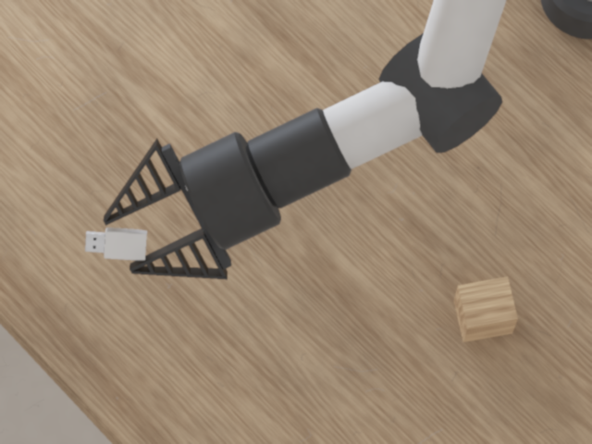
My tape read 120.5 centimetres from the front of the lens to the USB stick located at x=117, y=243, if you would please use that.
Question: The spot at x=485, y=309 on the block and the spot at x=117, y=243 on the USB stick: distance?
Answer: 25.4 centimetres.

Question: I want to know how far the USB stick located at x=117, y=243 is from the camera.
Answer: 120.5 centimetres.

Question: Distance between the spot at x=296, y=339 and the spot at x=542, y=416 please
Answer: 17.3 centimetres.

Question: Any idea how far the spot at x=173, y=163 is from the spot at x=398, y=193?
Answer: 21.9 centimetres.

